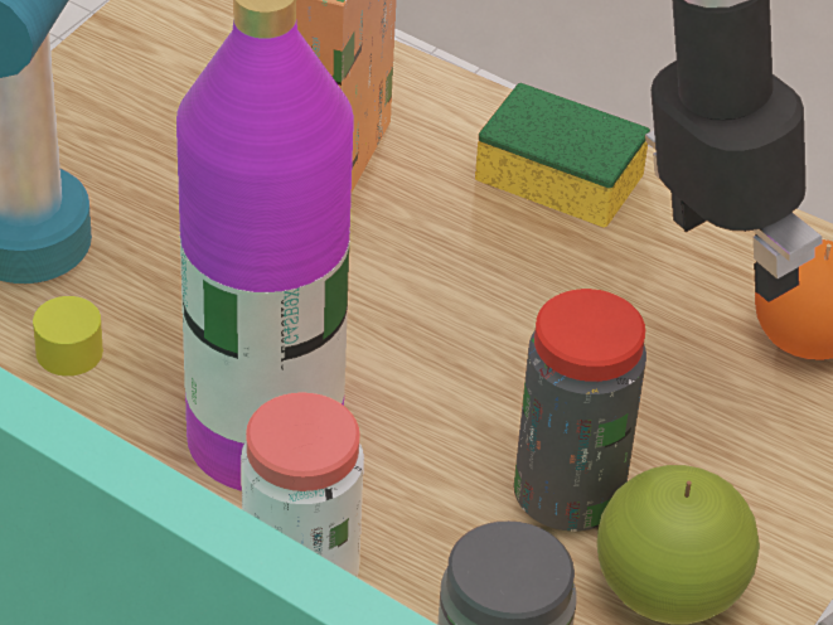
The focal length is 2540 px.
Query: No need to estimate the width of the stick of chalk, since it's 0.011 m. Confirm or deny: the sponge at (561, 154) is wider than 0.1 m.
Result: no
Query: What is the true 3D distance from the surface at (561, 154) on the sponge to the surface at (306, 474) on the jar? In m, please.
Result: approx. 0.36 m
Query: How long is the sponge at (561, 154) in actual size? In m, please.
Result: approx. 0.1 m
